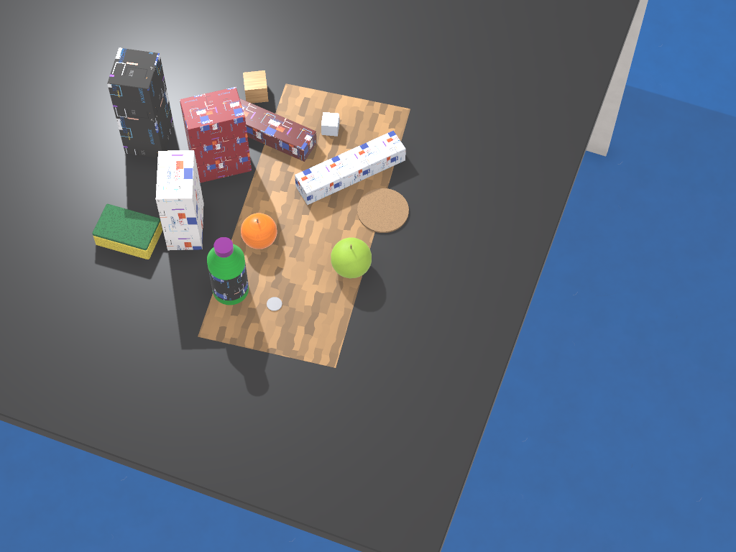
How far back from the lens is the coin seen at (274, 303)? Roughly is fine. approximately 2.3 meters
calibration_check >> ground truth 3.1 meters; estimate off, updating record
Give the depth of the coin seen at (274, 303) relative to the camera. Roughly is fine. 3.1 meters
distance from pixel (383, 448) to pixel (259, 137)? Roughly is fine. approximately 0.8 meters
